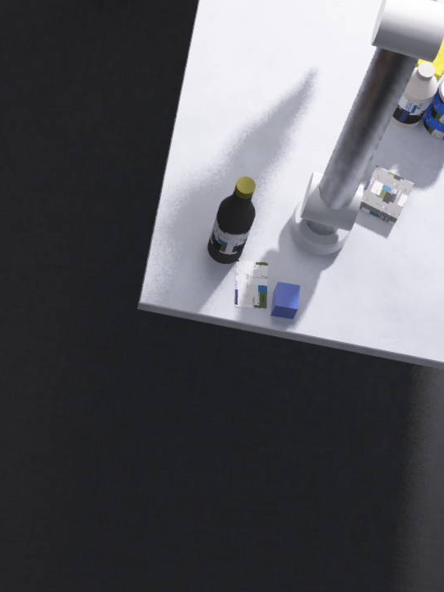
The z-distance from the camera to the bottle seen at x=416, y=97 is 2.28 m.
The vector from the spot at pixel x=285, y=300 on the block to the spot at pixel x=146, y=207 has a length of 1.18 m.
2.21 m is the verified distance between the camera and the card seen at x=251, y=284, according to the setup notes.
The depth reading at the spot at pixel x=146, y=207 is 3.28 m.
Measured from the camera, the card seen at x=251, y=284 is 2.21 m away.
